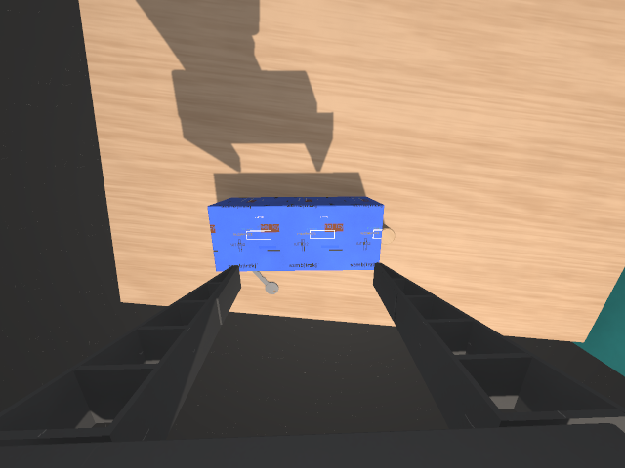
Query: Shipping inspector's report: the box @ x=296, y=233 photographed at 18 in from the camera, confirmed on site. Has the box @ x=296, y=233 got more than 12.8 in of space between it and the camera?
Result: Yep.
